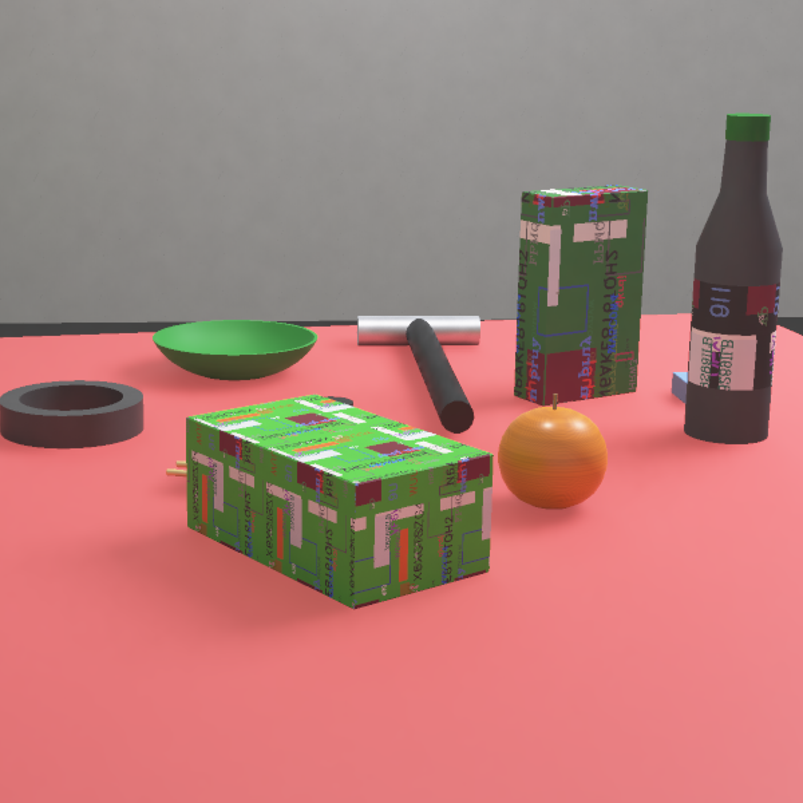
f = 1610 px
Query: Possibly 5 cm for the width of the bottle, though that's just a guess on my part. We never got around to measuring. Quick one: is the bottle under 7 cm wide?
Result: yes
